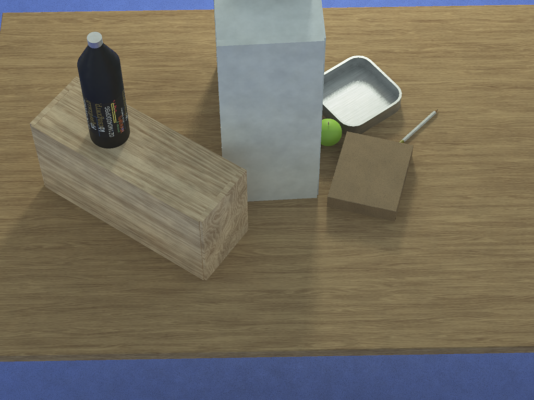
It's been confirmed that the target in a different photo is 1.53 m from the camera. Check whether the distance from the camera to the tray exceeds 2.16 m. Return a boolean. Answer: true
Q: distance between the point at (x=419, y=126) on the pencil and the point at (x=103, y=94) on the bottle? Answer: 0.84 m
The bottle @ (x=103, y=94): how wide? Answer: 0.08 m
